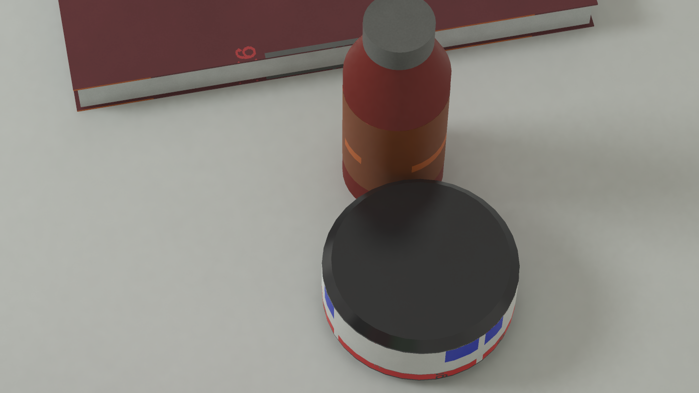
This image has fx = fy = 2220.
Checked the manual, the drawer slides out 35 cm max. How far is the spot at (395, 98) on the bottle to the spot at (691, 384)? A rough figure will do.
18 cm
